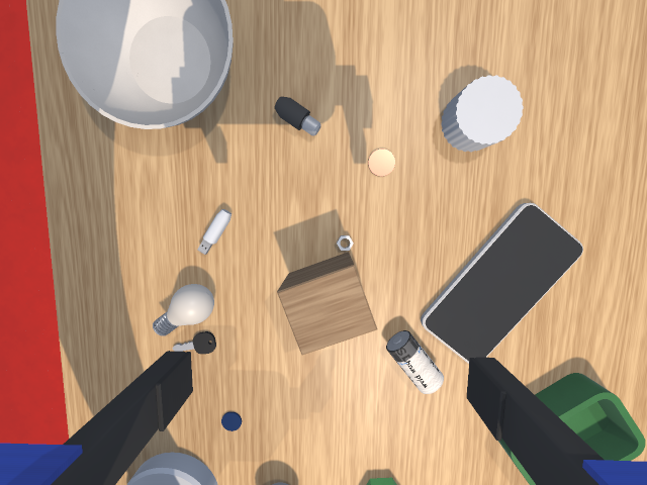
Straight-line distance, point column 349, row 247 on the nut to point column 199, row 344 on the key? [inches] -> about 6.6 inches
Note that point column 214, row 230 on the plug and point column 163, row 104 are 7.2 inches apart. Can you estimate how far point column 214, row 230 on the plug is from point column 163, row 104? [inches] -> 7.2 inches
